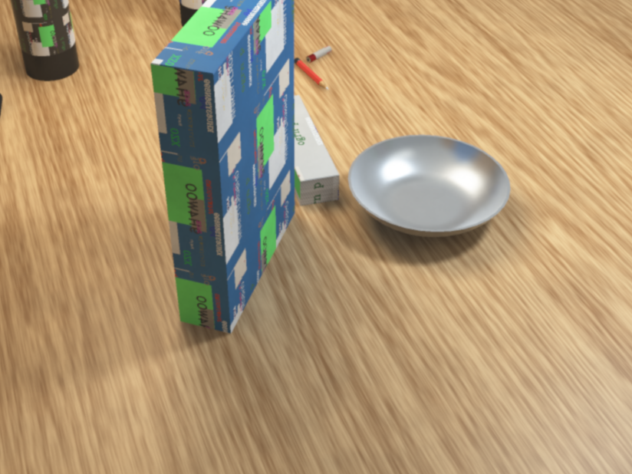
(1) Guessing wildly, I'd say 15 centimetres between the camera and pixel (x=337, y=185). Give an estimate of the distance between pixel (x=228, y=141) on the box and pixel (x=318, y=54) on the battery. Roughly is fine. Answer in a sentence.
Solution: As the crow flies, pixel (x=228, y=141) on the box to pixel (x=318, y=54) on the battery is 57 centimetres.
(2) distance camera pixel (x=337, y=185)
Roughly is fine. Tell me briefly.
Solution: The depth of pixel (x=337, y=185) is 109 centimetres.
